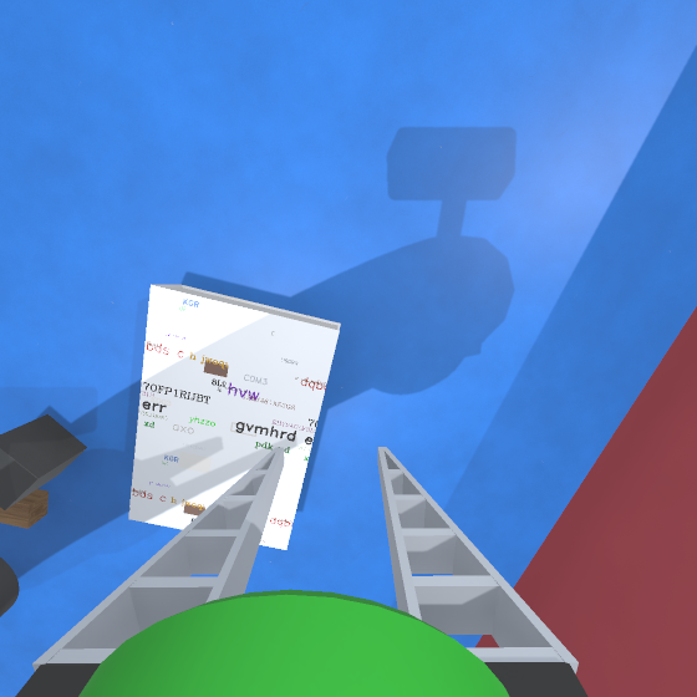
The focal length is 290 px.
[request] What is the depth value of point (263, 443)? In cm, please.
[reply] 21.2 cm from the camera.
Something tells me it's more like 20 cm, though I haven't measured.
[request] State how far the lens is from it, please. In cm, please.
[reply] Roughly 21.2 cm from the viewpoint.
